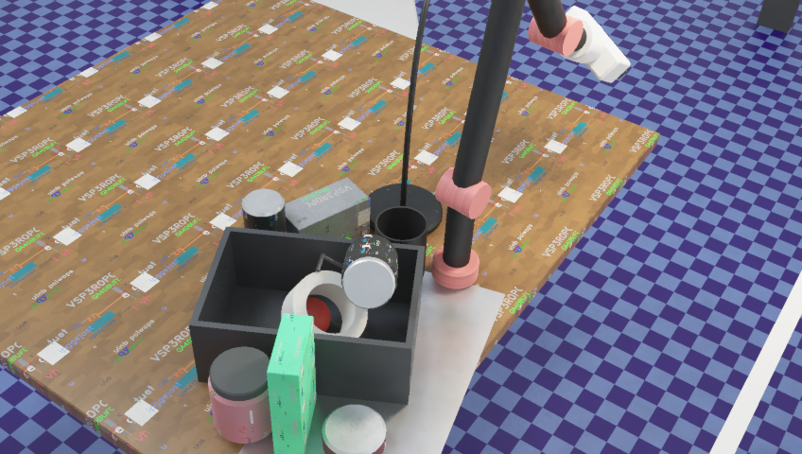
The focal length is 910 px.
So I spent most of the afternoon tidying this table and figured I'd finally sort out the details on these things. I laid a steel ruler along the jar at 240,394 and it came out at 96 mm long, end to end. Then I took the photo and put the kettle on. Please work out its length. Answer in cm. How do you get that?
Actual size ≈ 9.6 cm (given)
There's nothing to calculate: the length is 9.6 cm.
